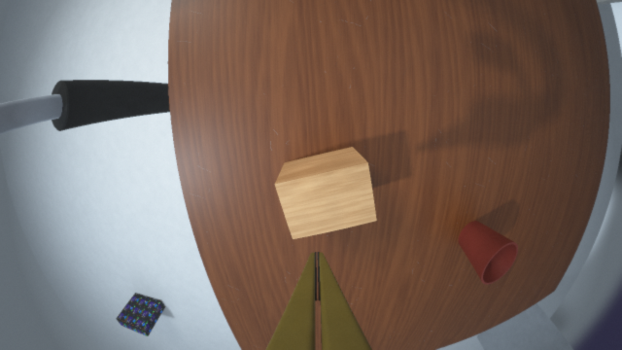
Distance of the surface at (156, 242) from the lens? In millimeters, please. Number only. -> 1048
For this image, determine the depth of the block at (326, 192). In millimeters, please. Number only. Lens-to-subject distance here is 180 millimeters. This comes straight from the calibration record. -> 180
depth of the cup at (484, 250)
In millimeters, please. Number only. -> 212
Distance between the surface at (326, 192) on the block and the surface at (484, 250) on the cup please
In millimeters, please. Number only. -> 226
